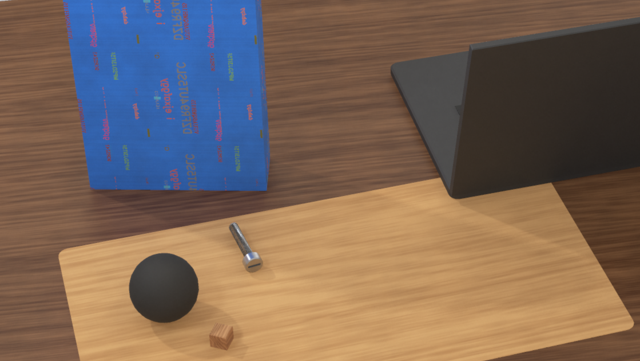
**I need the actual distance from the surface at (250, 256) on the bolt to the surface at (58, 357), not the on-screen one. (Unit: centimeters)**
21 centimetres.

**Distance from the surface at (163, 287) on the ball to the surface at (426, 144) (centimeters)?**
38 centimetres.

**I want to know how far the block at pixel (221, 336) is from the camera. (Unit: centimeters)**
155 centimetres.

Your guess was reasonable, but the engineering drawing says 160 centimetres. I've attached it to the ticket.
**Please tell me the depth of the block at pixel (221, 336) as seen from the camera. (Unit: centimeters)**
160 centimetres.

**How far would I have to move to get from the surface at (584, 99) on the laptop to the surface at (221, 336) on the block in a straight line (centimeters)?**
45 centimetres.

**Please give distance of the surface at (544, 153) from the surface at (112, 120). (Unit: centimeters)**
46 centimetres.

